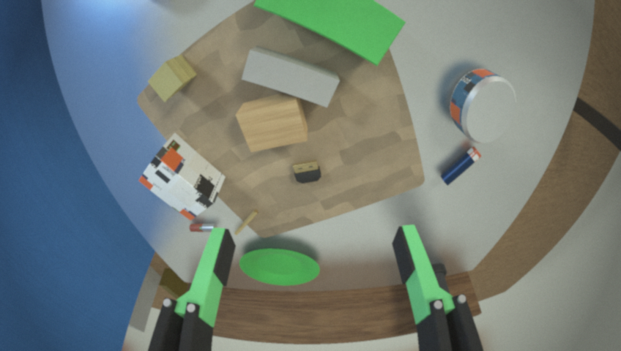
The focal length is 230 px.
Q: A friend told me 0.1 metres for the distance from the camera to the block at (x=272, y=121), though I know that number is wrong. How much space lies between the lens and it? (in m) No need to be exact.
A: 0.21
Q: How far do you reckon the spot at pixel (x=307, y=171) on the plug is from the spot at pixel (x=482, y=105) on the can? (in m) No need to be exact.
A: 0.22
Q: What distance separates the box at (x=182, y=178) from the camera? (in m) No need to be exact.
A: 0.23
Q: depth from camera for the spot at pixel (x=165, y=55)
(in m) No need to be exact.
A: 0.19
